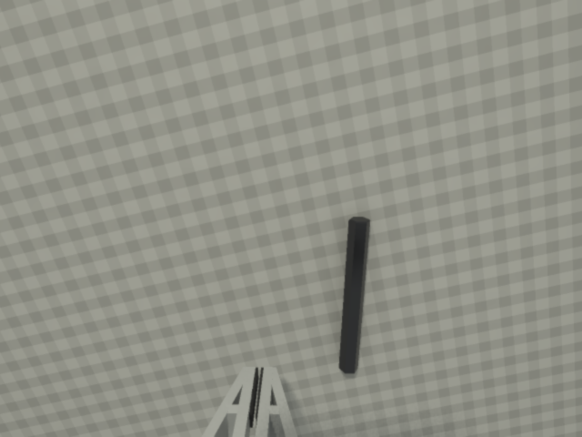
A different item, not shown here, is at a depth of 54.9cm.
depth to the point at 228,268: 13cm
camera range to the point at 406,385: 14.6cm
